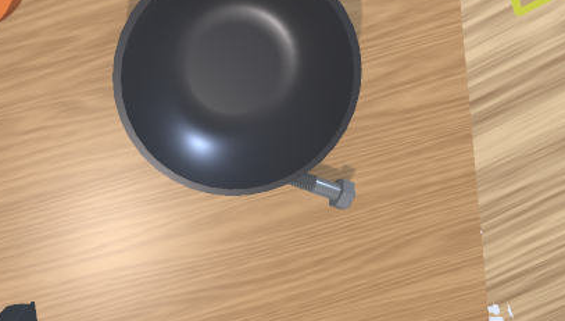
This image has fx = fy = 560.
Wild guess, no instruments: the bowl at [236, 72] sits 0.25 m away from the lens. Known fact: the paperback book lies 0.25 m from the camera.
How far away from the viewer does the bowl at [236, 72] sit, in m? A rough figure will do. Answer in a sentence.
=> The range from the camera to the bowl at [236, 72] is 0.23 m.
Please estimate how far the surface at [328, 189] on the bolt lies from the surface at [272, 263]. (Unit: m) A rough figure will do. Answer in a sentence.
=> Measured in 3D, the distance from the surface at [328, 189] on the bolt to the surface at [272, 263] is 0.05 m.
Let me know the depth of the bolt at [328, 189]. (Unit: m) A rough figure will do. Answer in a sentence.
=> The camera is separated from the bolt at [328, 189] by 0.25 m.
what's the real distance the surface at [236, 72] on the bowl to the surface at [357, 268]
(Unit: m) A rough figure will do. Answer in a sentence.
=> From the surface at [236, 72] on the bowl to the surface at [357, 268] it is 0.12 m.
